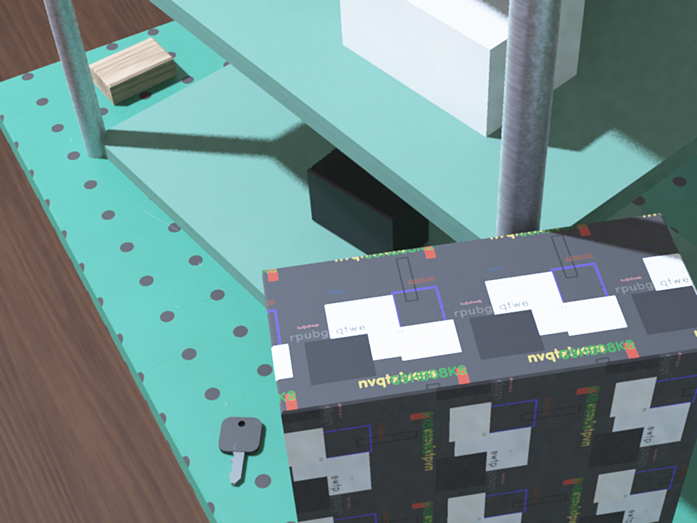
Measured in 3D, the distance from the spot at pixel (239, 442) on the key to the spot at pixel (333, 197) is 152 millimetres.
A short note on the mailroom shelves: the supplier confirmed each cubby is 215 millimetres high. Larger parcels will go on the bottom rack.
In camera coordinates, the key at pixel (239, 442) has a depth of 638 millimetres.
